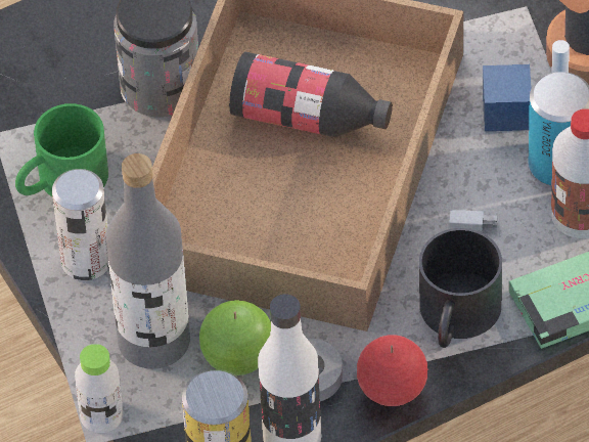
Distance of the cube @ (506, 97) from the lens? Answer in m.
About 4.74 m.
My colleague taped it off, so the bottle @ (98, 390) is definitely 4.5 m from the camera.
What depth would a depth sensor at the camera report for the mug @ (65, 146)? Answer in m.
It's 4.77 m away.
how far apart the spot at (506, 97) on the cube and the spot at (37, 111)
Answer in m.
Straight line: 0.51 m.
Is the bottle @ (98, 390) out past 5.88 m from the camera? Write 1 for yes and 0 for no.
0
